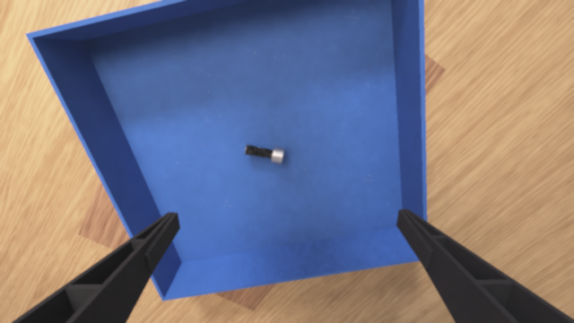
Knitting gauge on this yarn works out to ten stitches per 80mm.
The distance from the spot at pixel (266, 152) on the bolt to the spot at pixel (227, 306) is 199mm.
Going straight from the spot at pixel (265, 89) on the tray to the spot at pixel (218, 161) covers 76mm.
